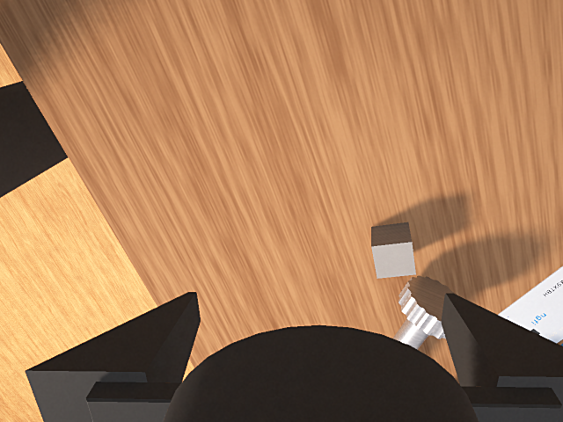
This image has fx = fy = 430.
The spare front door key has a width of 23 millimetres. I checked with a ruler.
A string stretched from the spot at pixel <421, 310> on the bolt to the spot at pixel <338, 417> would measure 240 millimetres.
